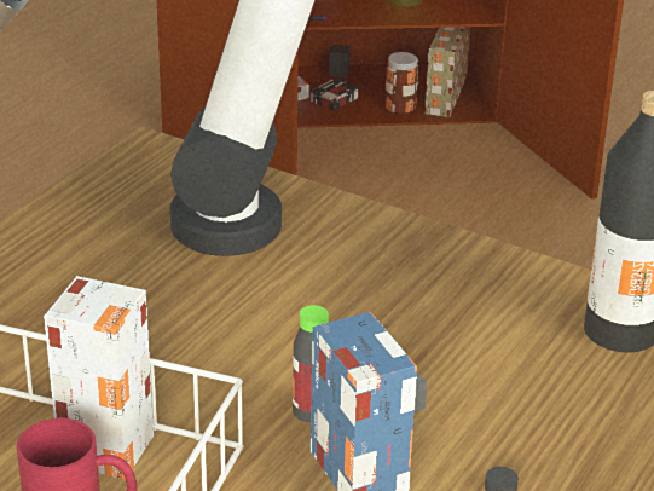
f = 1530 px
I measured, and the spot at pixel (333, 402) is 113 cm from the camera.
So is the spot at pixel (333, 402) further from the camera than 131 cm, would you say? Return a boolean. false
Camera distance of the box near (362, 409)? 109 cm
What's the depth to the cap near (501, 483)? 116 cm
